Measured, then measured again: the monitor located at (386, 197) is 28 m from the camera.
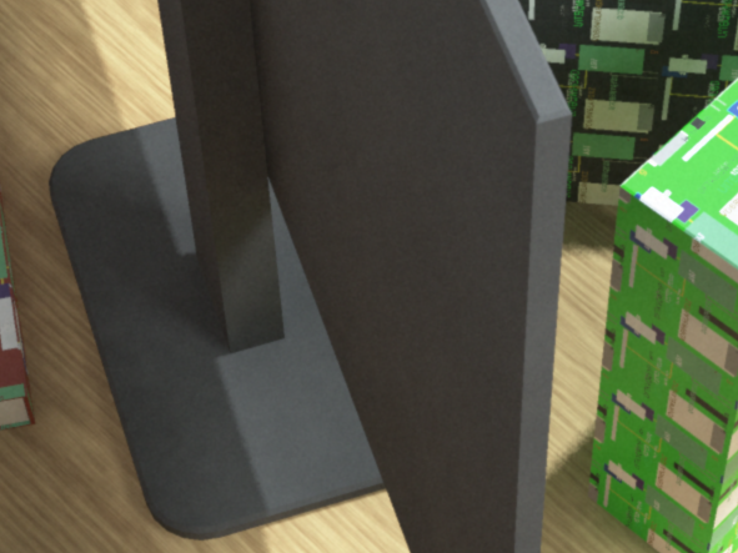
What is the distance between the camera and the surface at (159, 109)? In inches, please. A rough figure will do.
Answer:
45 inches
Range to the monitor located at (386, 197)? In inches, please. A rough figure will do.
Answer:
I think there's been a mix-up: it looks like 28 inches, not 28 m.
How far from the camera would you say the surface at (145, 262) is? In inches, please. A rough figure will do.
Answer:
42 inches
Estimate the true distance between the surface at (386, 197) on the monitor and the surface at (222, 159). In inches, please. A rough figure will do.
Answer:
9 inches
